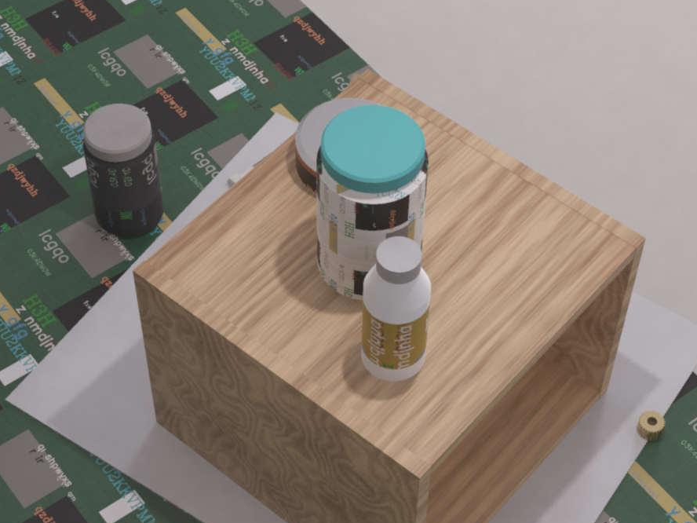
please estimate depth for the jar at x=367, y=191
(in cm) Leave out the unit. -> 108
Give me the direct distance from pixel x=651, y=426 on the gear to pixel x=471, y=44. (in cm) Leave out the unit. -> 137
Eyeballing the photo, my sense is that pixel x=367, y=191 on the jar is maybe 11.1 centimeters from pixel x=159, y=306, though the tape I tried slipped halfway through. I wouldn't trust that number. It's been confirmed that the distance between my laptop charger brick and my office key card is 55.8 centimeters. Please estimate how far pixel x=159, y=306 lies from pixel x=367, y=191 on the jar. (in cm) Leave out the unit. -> 21.2
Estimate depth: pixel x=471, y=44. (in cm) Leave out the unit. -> 262.6
